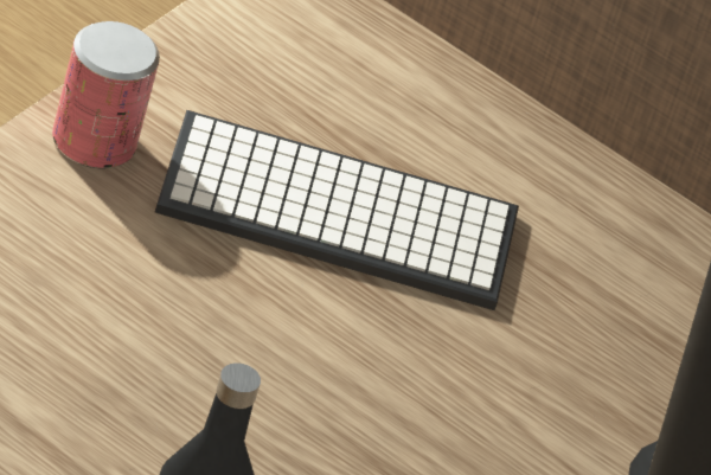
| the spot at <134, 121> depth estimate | 4 m. |
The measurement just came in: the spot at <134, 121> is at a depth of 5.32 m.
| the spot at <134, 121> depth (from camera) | 5.32 m. |
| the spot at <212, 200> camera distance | 5.33 m. |
